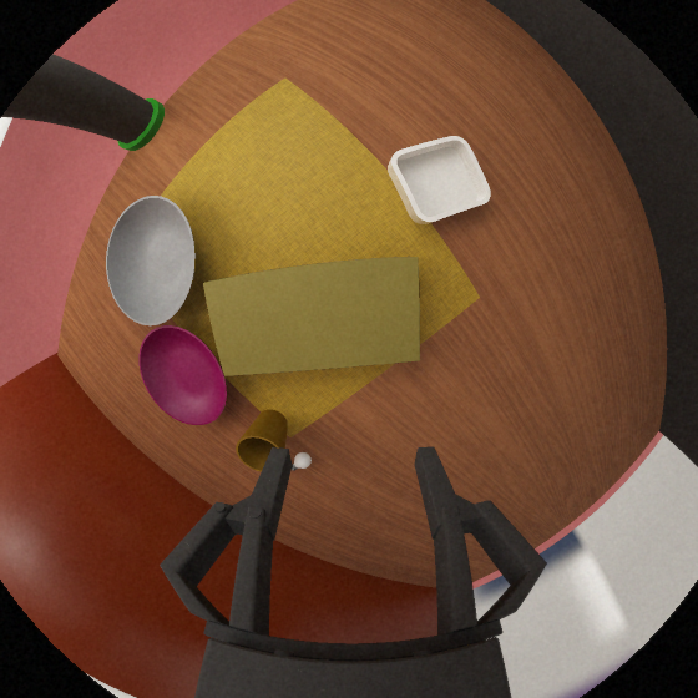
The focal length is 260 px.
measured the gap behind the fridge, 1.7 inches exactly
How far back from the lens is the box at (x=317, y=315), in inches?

I'd estimate 10.9 inches.

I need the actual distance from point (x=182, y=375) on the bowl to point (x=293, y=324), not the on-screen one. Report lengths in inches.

Roughly 8.6 inches in a straight line.

